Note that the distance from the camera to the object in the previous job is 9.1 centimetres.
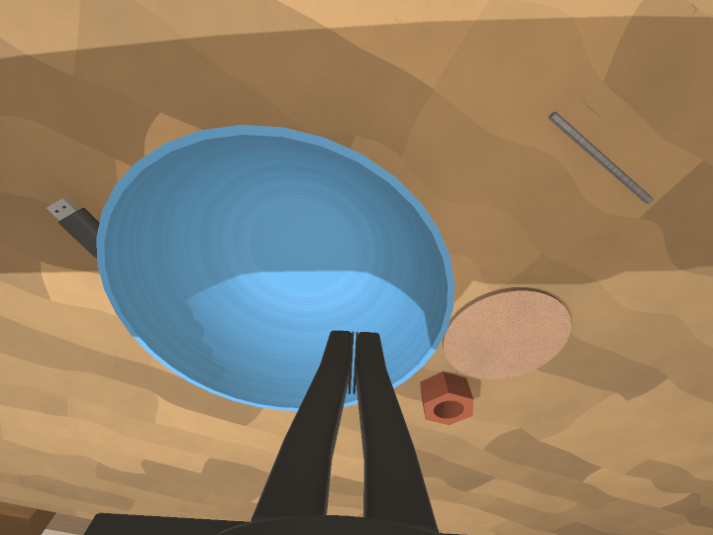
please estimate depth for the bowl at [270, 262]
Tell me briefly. Roughly 19.8 centimetres.
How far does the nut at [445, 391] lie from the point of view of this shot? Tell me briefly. Depth: 24.2 centimetres.
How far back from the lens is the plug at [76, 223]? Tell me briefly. Estimated at 18 centimetres.
